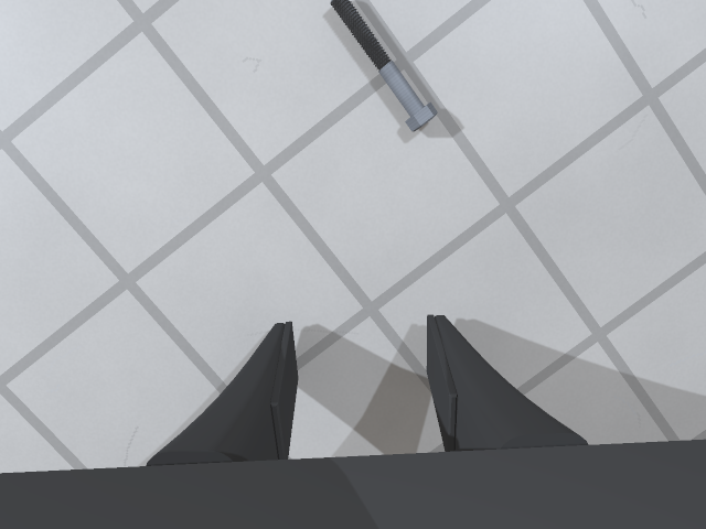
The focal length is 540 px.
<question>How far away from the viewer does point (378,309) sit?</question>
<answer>0.132 m.</answer>
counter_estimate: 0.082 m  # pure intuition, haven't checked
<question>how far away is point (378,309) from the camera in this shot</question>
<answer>0.132 m.</answer>
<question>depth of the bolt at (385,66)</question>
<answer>0.117 m.</answer>
